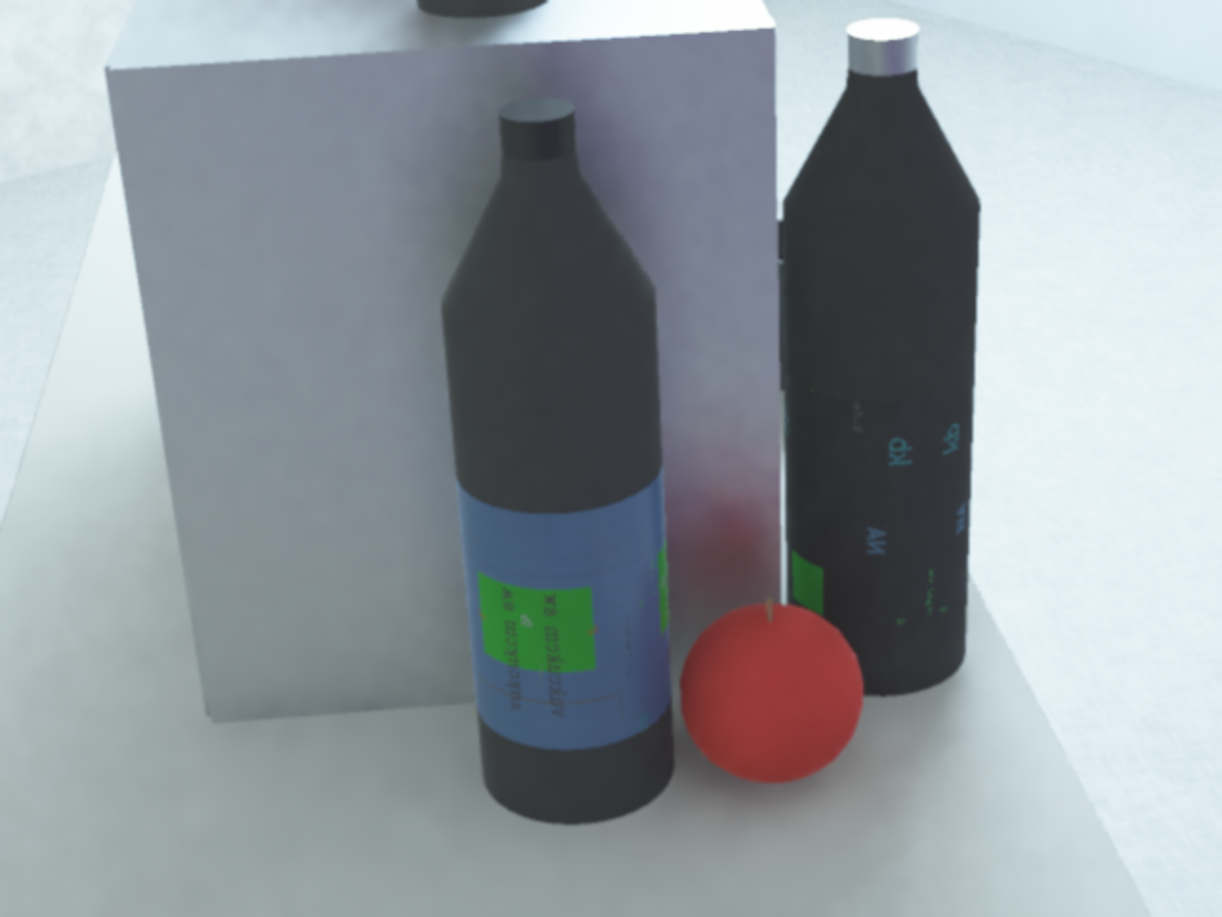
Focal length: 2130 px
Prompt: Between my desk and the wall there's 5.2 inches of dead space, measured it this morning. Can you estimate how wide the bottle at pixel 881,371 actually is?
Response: Probably around 3.4 inches.

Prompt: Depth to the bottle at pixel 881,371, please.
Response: Close to 36.8 inches.

